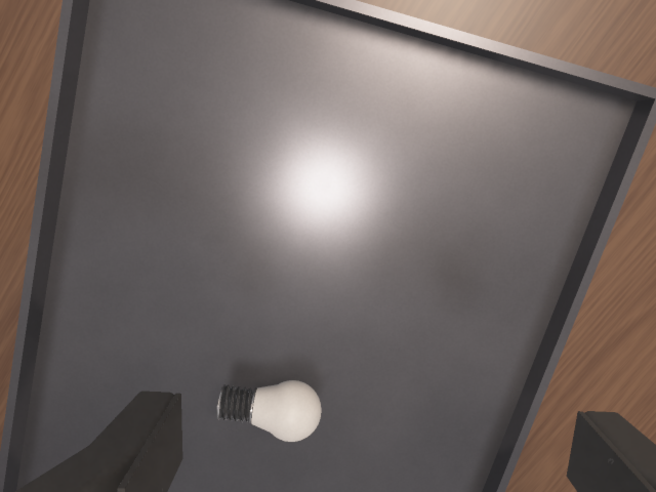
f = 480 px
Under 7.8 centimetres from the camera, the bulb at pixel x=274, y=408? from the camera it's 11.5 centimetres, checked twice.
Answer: No
